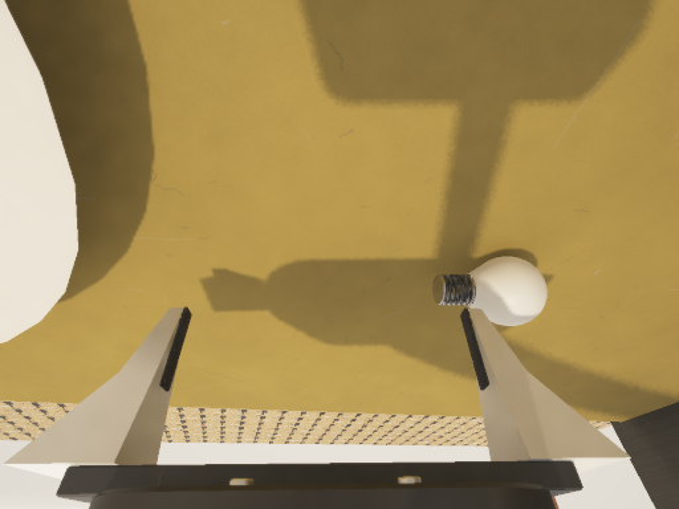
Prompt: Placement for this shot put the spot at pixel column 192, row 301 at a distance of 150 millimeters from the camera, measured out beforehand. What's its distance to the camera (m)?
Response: 0.15m.

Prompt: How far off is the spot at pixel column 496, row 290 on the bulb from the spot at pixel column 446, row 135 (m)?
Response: 0.058m.

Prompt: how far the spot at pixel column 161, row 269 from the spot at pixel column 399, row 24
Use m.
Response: 0.115m.

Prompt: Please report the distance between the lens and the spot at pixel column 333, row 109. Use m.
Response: 0.089m.

